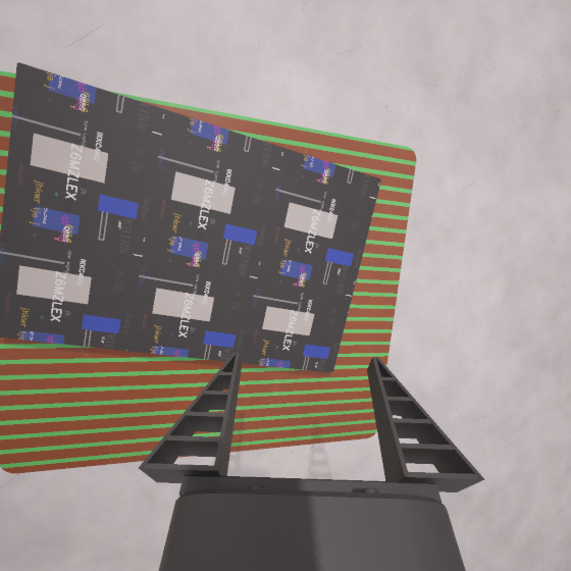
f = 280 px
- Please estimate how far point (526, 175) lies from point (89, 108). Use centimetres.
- 37.3 centimetres
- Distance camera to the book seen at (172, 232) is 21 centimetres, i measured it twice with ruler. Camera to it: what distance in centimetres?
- 21 centimetres
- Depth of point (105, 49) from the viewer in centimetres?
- 19.1 centimetres
